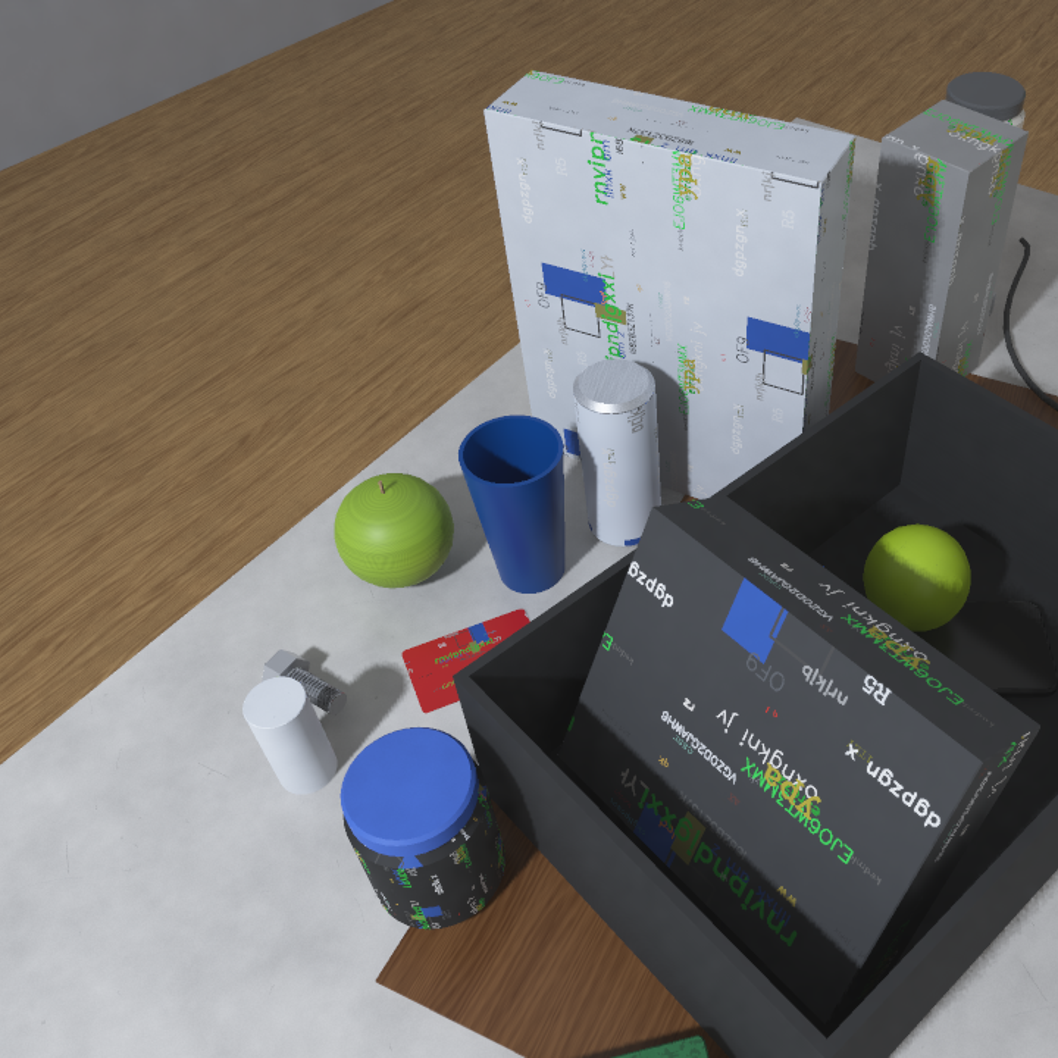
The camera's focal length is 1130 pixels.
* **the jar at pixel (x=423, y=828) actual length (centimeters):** 11.2
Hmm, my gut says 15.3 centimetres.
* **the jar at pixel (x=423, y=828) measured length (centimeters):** 11.2
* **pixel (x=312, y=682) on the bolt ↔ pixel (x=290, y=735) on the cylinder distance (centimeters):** 7.8
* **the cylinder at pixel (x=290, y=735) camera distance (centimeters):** 63.6
